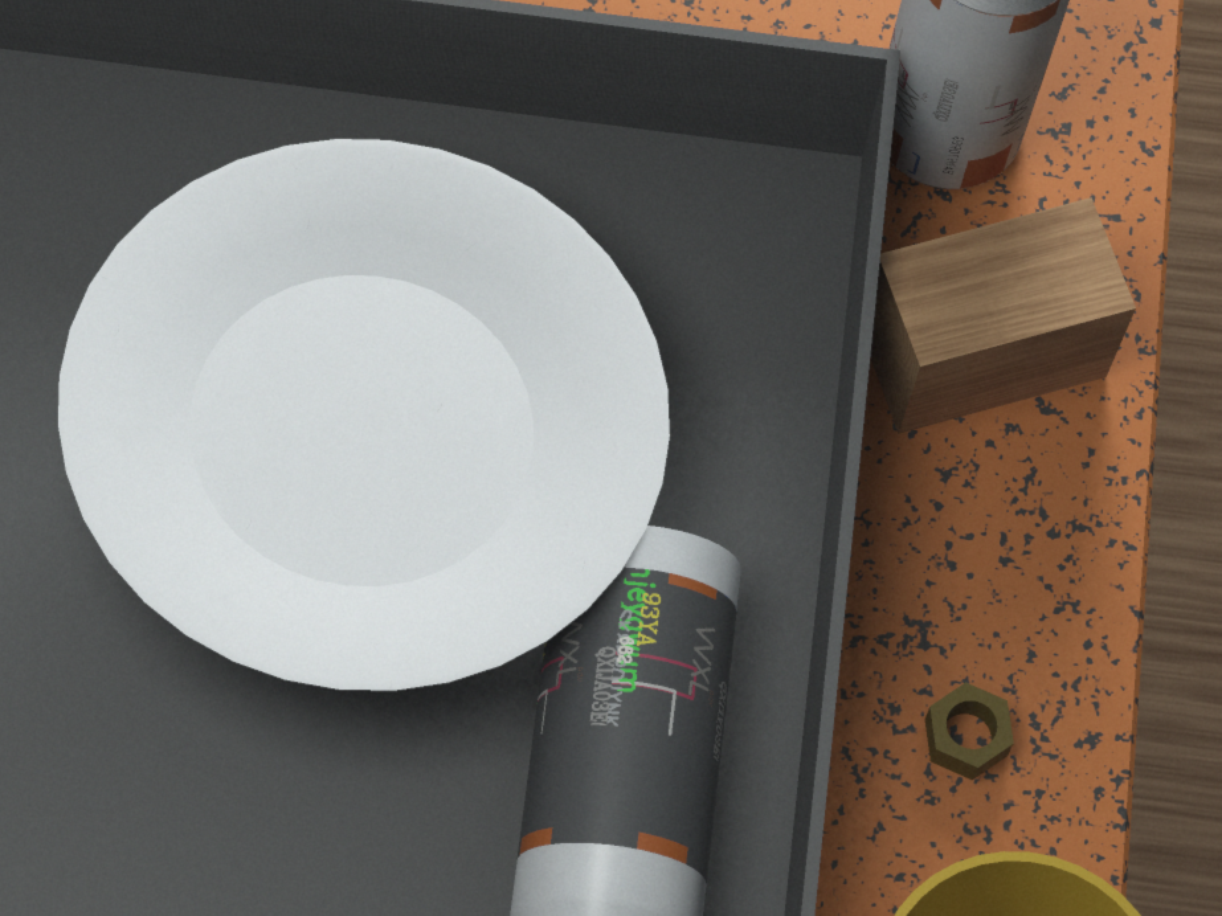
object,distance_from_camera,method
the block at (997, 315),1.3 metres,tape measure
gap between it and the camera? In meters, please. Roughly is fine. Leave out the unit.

1.3

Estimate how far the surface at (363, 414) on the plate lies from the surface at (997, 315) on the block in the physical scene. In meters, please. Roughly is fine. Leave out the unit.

0.2

